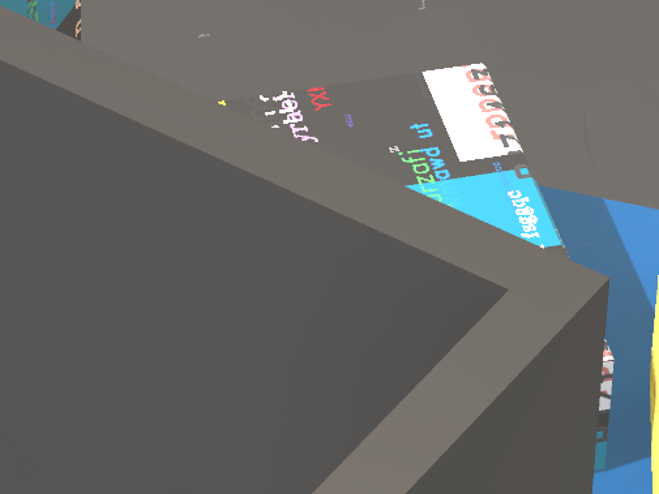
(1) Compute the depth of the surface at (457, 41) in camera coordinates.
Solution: 2216 mm
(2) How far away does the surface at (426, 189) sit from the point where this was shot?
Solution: 952 mm
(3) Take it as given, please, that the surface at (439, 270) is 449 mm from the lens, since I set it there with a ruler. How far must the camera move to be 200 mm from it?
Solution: 249 mm
